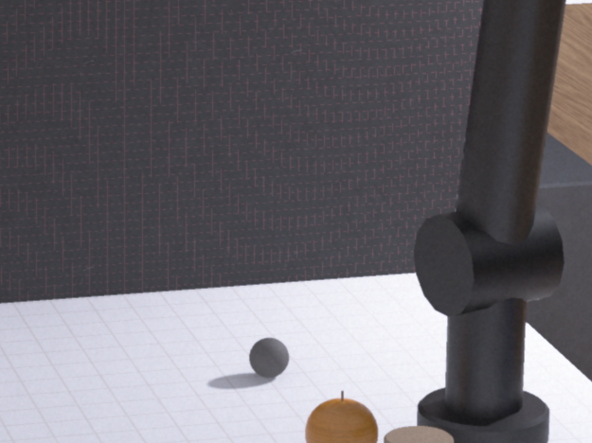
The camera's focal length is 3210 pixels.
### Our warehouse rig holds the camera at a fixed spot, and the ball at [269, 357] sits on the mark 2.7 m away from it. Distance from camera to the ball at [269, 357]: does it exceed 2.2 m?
Yes.

